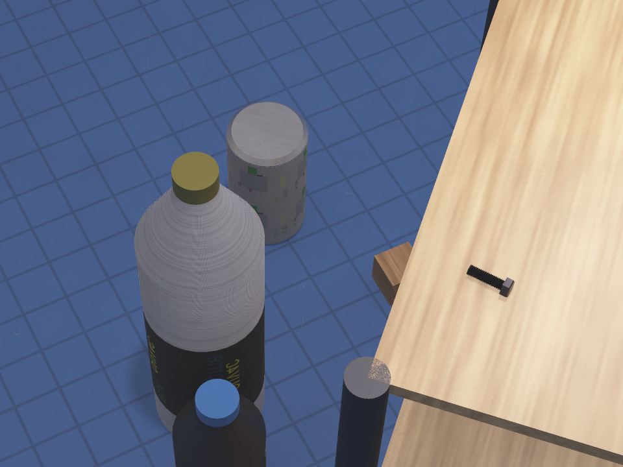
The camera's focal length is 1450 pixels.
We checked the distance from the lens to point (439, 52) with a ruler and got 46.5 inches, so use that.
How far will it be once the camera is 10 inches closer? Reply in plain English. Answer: That would be 36.5 inches.
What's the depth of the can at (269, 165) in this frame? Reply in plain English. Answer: The camera depth at the can at (269, 165) is 38.9 inches.
